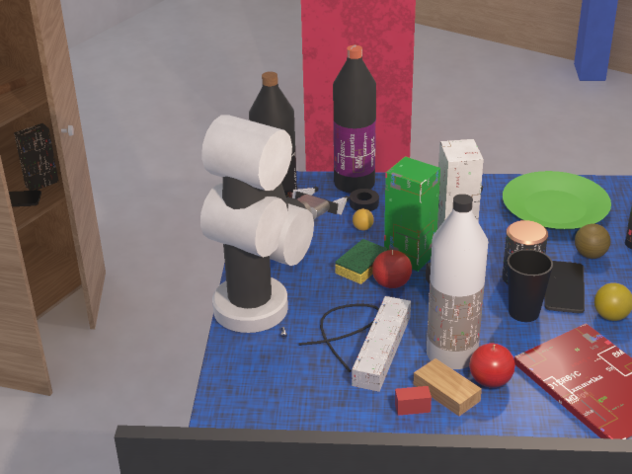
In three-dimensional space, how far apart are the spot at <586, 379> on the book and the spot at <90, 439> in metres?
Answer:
1.42
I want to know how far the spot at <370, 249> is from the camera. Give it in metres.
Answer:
2
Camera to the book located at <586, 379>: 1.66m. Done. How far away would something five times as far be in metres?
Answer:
8.3
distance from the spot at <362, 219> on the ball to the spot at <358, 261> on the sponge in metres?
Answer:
0.13
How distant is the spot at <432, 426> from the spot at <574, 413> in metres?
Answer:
0.22
